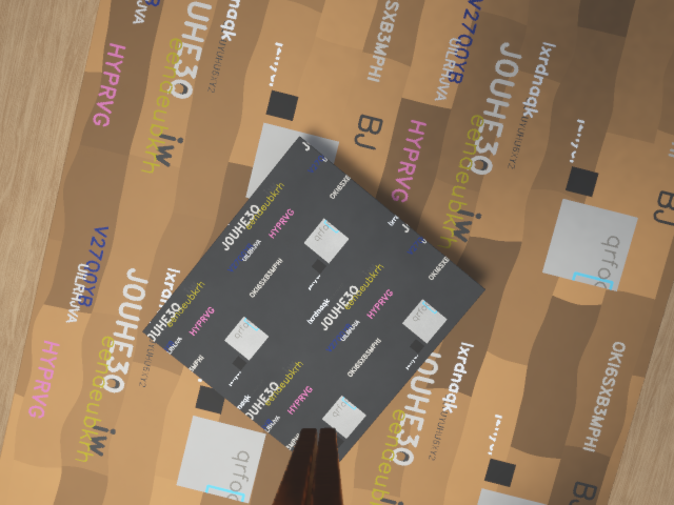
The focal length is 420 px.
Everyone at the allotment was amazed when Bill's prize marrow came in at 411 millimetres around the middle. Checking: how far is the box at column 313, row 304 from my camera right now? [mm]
387
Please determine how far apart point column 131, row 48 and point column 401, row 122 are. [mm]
271
